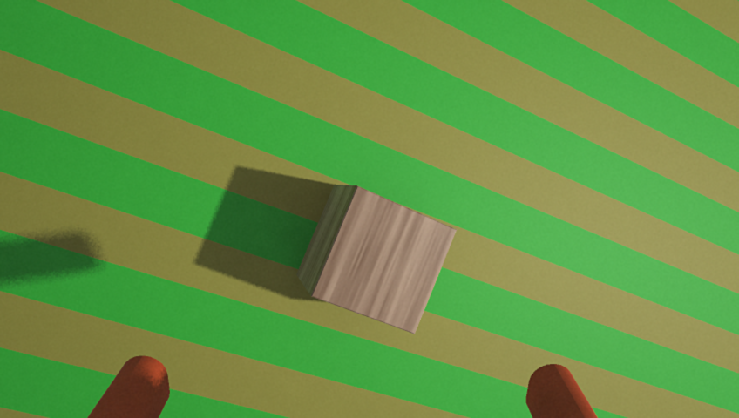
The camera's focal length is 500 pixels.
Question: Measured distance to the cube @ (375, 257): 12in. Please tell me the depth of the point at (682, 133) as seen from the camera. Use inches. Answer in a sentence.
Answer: That's 17.6in.

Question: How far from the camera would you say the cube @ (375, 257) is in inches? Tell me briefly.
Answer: 12in.

